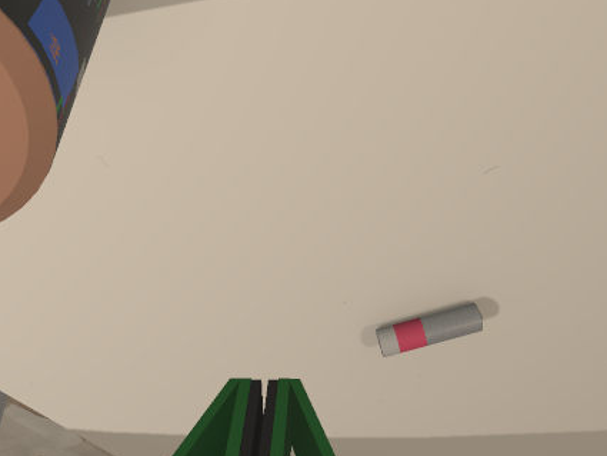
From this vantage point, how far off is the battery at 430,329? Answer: 327 mm
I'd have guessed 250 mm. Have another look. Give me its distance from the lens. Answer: 327 mm
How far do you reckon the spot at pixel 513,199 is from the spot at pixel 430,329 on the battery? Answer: 72 mm
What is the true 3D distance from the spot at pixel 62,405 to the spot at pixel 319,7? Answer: 225 mm
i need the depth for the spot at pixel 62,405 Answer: 341 mm
